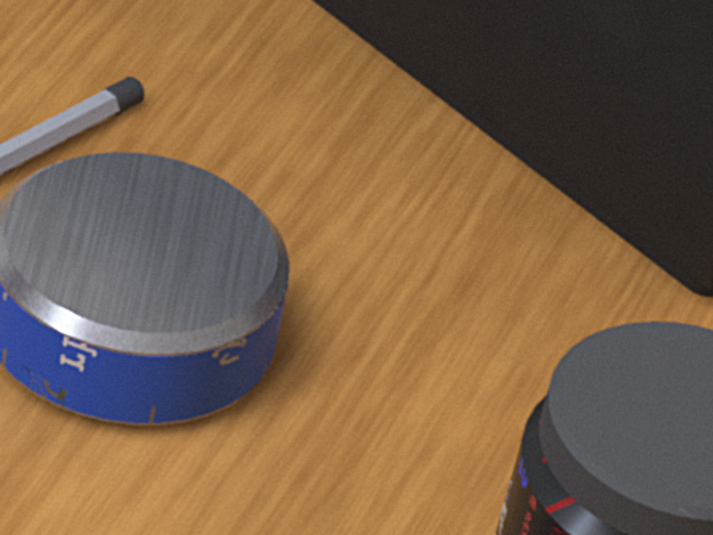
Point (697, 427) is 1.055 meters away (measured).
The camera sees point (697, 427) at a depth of 1.055 meters.
